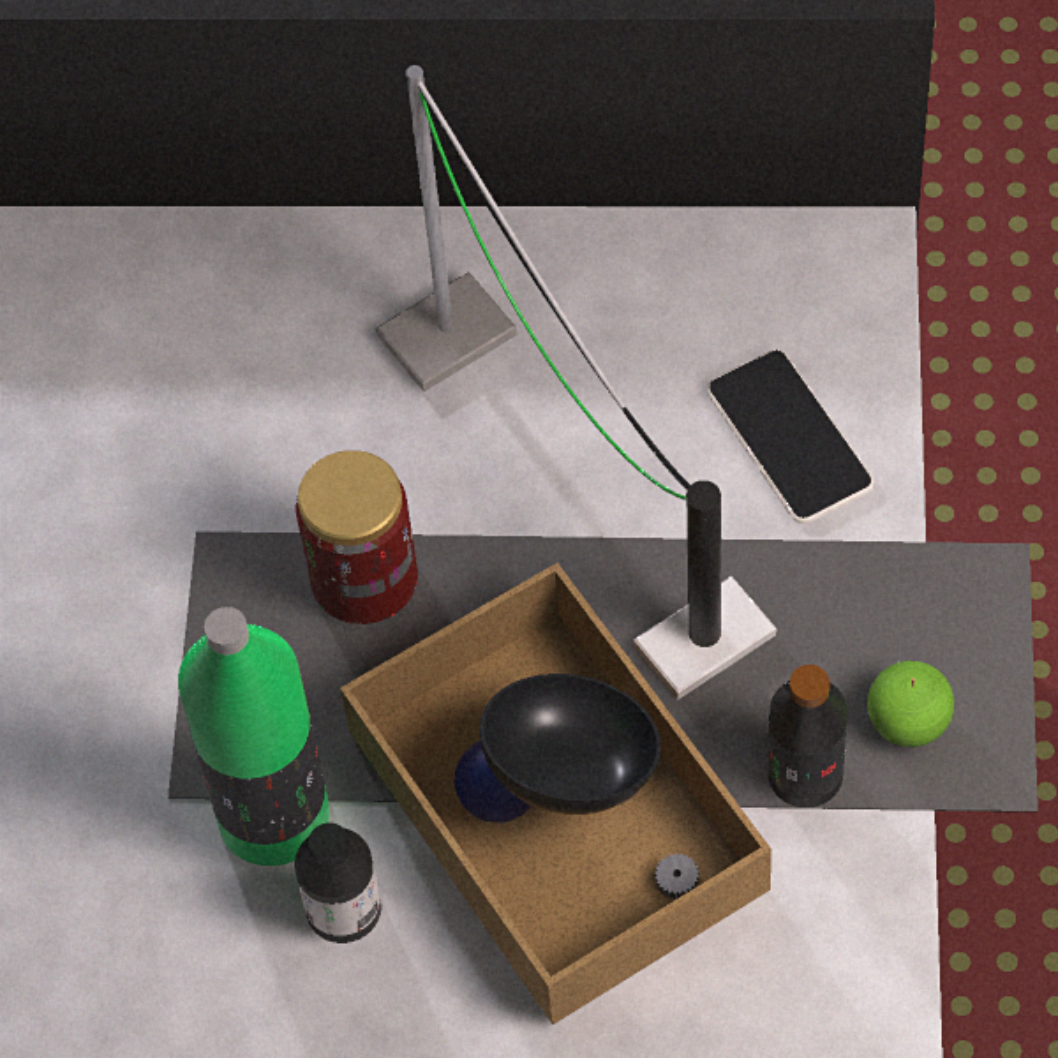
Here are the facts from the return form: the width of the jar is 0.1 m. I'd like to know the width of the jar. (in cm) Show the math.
Actual span = 10.0 cm (given)
So the width is 10.0 cm.
